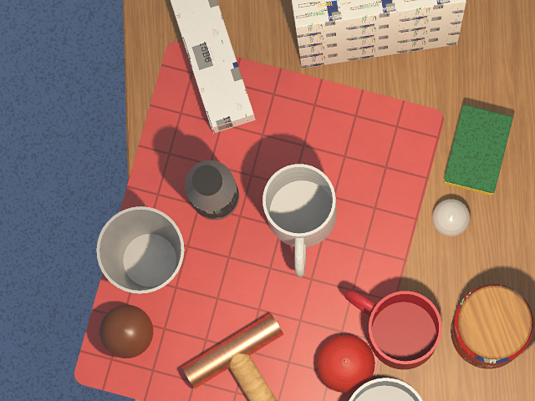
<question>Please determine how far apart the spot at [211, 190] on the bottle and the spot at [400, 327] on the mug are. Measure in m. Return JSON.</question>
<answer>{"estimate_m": 0.27}</answer>
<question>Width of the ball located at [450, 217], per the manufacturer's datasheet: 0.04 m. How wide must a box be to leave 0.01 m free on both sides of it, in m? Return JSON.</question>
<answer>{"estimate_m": 0.06}</answer>
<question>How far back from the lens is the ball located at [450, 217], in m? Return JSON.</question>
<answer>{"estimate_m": 2.43}</answer>
